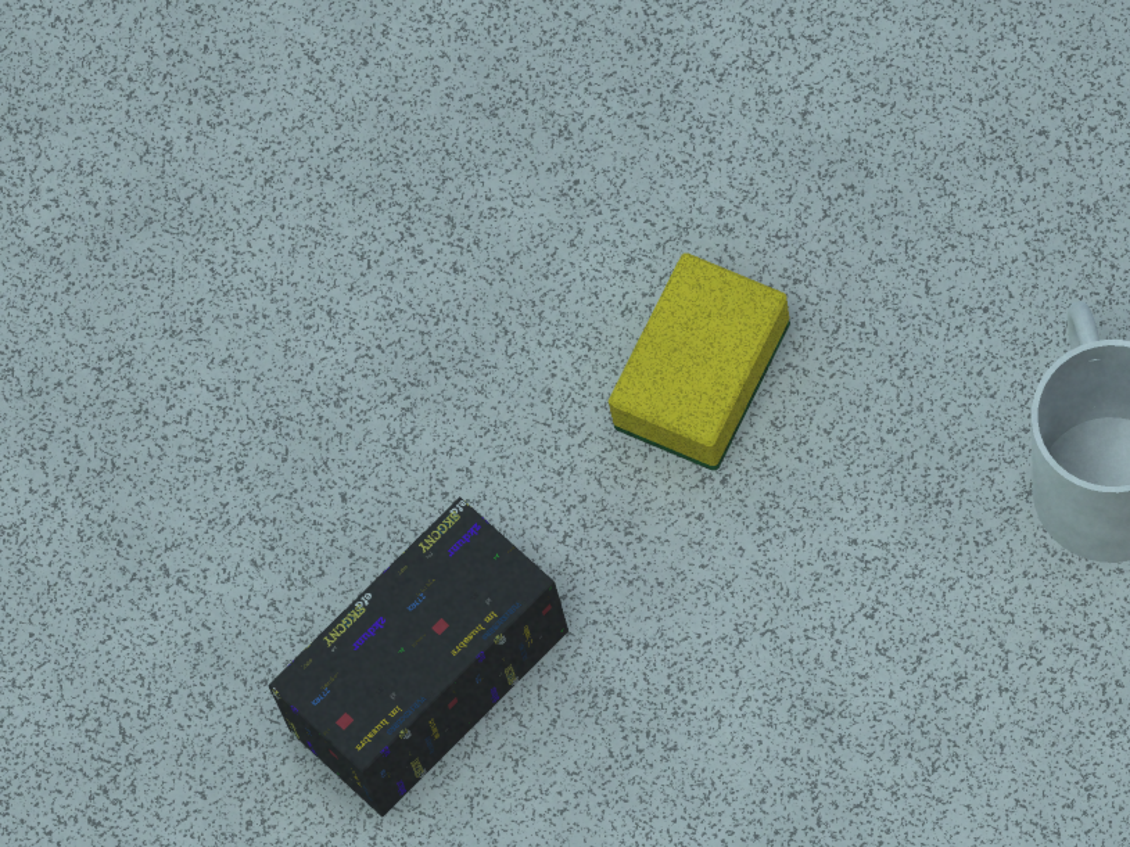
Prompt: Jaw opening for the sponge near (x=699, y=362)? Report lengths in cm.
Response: approximately 6 cm

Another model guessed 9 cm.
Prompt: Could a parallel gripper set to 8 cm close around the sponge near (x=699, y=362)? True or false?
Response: true

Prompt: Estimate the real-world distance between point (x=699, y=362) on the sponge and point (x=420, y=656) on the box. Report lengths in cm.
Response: approximately 21 cm

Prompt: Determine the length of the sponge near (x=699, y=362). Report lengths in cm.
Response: approximately 9 cm

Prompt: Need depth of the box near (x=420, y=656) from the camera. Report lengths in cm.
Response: approximately 242 cm

